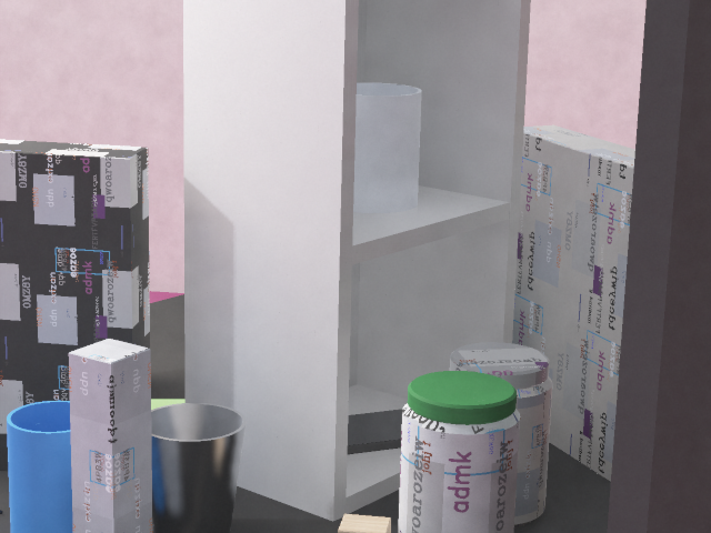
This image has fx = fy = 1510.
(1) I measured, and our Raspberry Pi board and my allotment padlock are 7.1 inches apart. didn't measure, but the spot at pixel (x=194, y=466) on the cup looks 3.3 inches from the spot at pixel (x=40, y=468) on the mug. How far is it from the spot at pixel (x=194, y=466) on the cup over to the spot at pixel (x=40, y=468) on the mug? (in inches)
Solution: 4.5 inches
